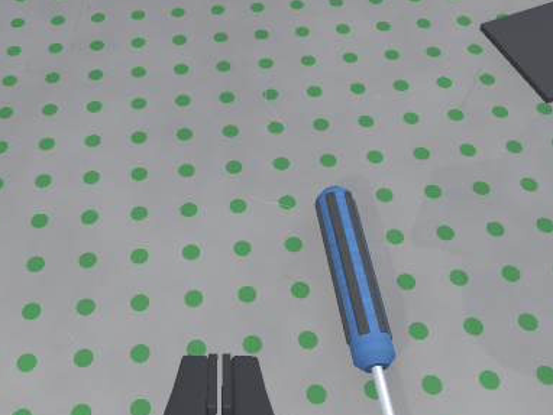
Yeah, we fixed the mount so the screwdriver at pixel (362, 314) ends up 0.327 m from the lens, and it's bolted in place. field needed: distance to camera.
0.327 m
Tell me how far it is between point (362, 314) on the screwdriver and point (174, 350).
0.087 m
